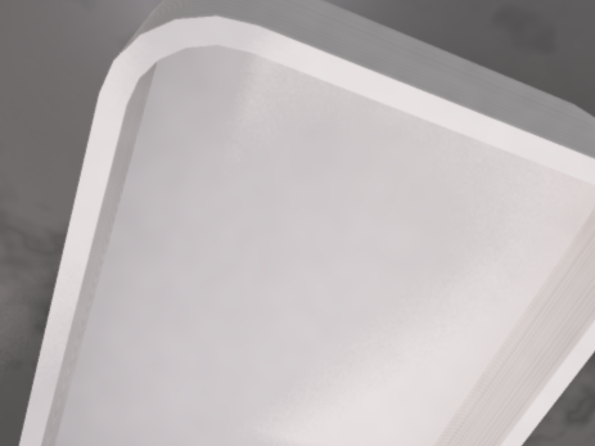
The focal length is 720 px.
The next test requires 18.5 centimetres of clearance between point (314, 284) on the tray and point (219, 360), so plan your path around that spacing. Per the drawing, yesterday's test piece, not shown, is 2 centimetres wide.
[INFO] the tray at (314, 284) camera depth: 14.5 centimetres
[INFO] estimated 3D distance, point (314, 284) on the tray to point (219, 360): 2.9 centimetres
